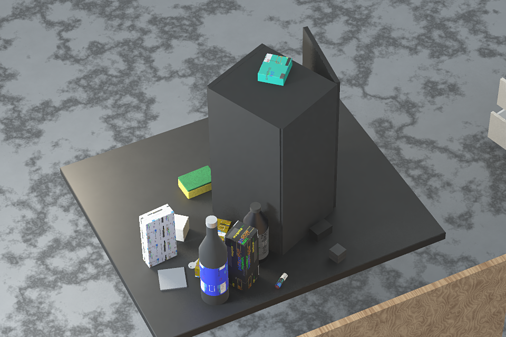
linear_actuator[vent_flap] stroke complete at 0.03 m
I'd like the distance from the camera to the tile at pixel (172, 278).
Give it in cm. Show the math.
Physical size ≈ 7.1 cm
Endpoints: (159, 280), (185, 277)
Size in pixels = √((185 - 159)² + (280 - 277)²) = 26 px
Focal length ≈ 1520 px
Depth = focal length × physical size / size in pixels = 1520 × 7.1 / 26 = 415.1 cm
